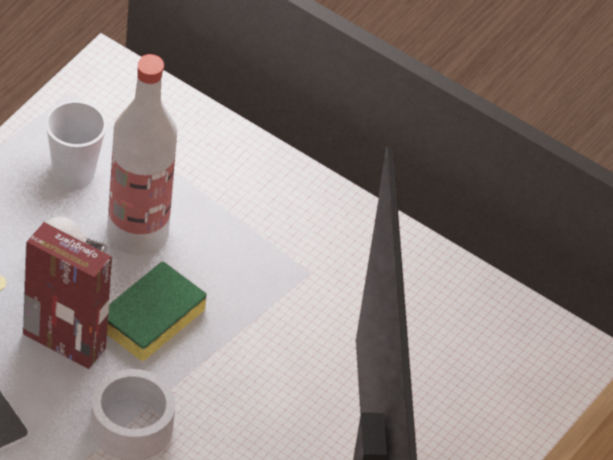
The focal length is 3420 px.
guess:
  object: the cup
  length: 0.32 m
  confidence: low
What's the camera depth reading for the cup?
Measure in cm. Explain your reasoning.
Physical size ≈ 10.6 cm
Opposite edges: (76, 101), (76, 188)
Size in pixels = 188 − 101 = 87 px
Depth = focal length × physical size / size in pixels = 3420 × 10.6 / 87 = 416.7 cm
